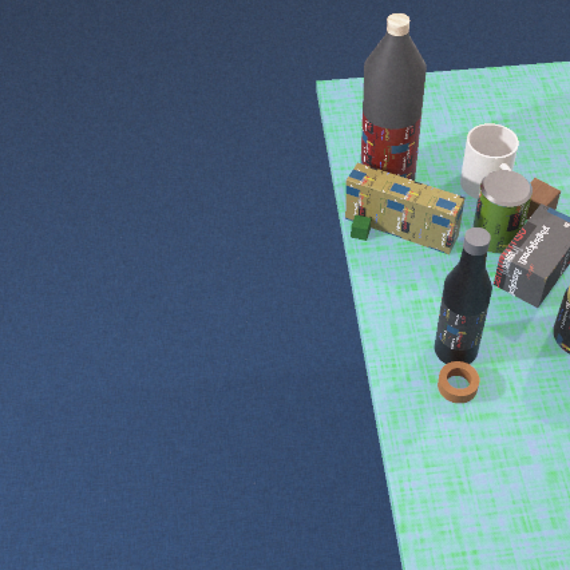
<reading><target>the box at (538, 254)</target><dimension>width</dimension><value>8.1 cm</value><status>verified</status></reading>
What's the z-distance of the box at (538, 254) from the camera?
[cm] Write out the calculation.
True size = 8.1 cm, as given
Endpoints: (515, 237), (562, 271)
Size in the image = sqrt((562 - 515)^2 + (271 - 237)^2) = 58 px
Focal length: about 870 px
Depth = focal length * true size / size in the image = 870 * 8.1 / 58 = 121.5 cm
